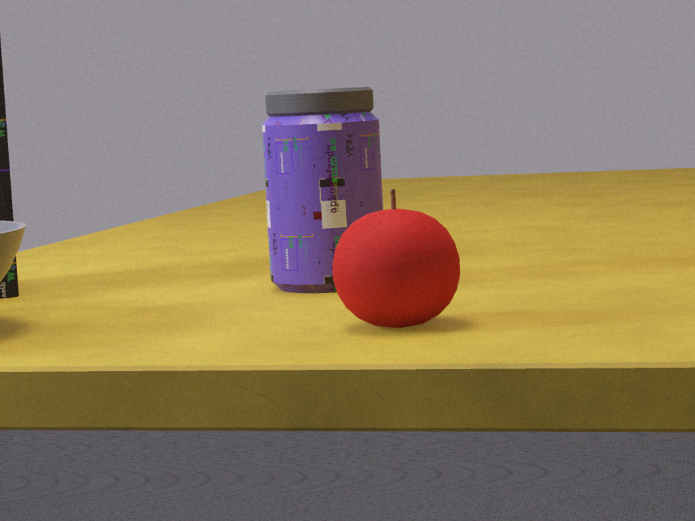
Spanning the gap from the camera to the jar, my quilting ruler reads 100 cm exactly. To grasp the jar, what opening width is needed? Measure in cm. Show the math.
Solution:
Depth ≈ 100.0 cm (your figure)
Endpoints: (266, 193), (381, 188)
Size in pixels = √((381 − 266)² + (193 − 188)²) = 115 px
Focal length ≈ 1620 px
Actual size = depth × size in pixels ÷ focal length = 100.0 × 115 ÷ 1620 = 7.1 cm
